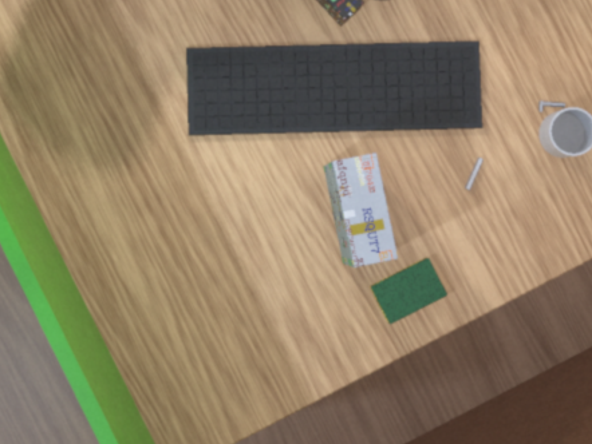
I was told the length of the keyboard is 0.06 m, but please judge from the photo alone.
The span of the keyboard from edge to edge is 0.13 m.
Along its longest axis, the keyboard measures 0.43 m.
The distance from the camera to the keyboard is 2.66 m.
